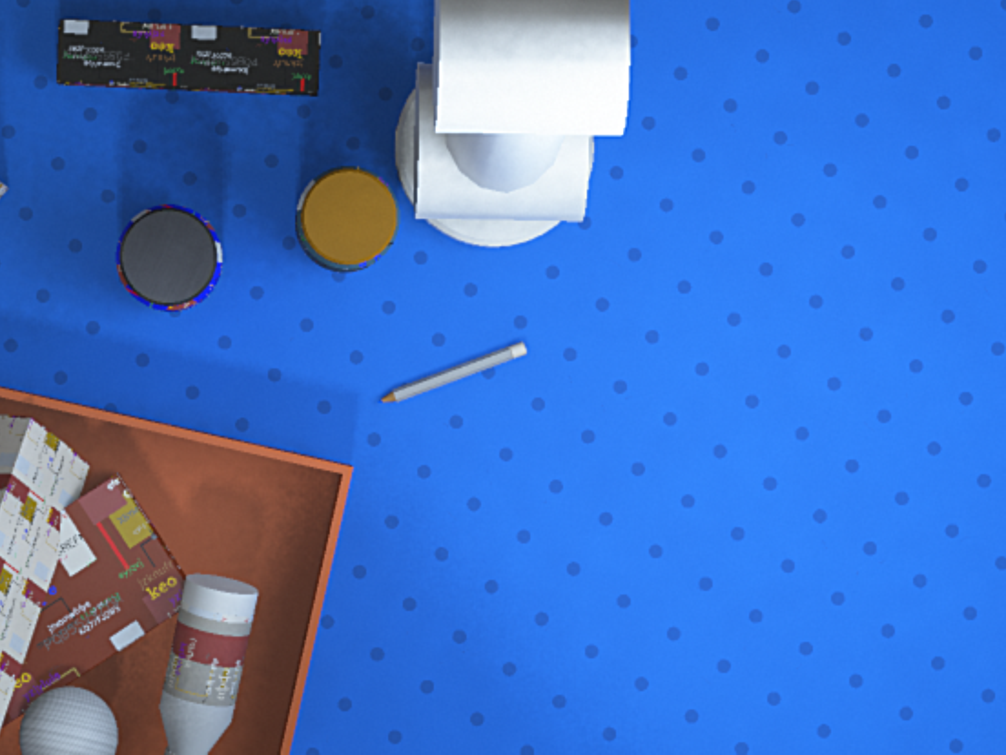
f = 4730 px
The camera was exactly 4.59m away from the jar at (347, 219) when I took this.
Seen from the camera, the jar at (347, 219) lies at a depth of 4.59m.
